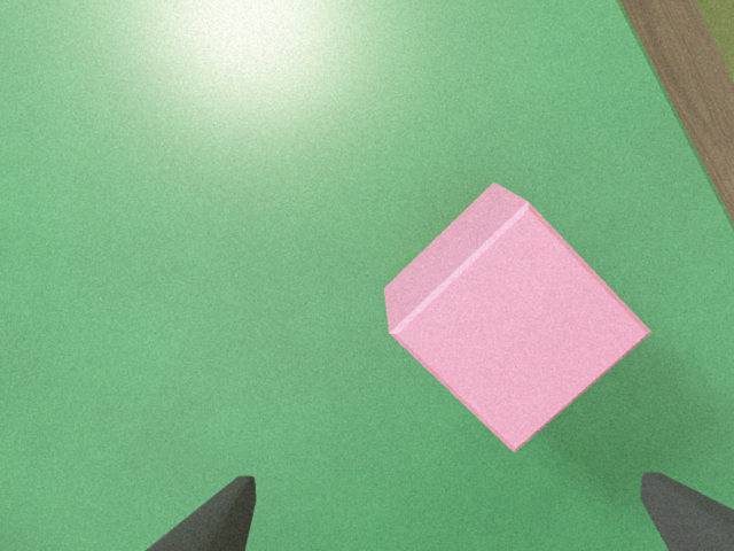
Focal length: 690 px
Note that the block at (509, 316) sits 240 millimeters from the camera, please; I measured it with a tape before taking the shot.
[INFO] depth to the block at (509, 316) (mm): 240
